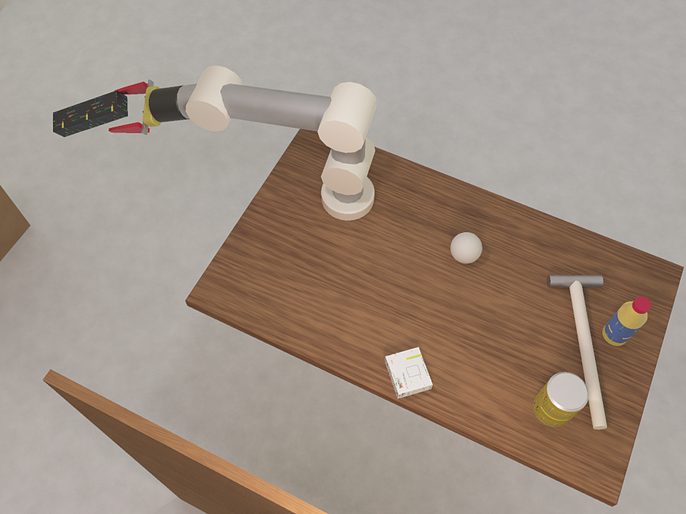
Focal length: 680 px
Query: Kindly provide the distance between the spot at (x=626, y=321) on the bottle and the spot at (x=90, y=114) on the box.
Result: 1.2m
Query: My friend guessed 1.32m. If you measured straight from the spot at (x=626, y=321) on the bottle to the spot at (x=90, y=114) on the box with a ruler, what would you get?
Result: 1.2m
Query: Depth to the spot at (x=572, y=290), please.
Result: 1.42m
